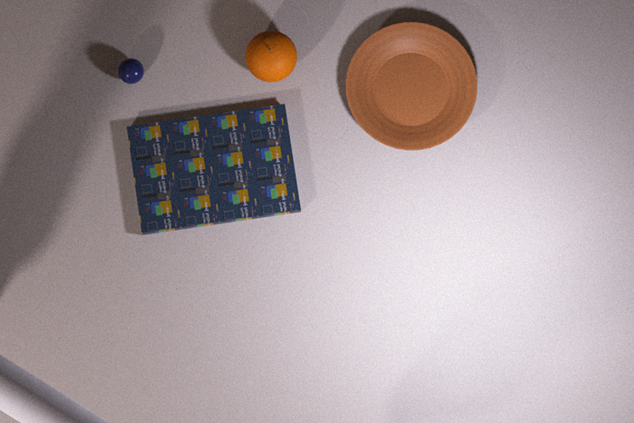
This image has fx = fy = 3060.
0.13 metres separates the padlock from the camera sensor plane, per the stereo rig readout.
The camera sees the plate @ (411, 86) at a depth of 4.69 metres.
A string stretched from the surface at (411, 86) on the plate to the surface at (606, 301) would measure 0.44 metres.
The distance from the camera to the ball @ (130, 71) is 4.65 metres.
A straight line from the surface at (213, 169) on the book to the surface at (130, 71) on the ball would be 0.2 metres long.
